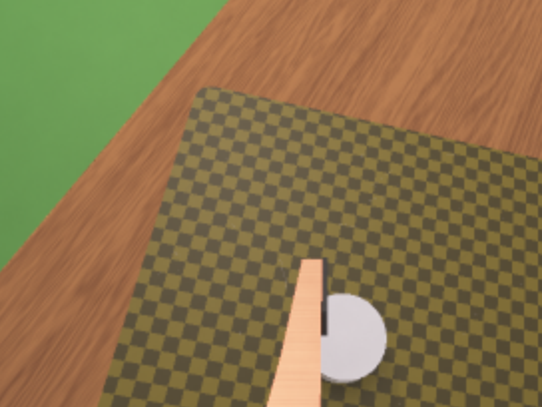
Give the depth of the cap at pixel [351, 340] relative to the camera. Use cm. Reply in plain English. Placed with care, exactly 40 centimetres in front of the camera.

The camera is 40 centimetres from the cap at pixel [351, 340].

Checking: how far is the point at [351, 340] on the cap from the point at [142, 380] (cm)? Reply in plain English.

I get 13.9 centimetres.

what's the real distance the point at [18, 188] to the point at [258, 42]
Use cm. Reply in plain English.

I get 80.3 centimetres.

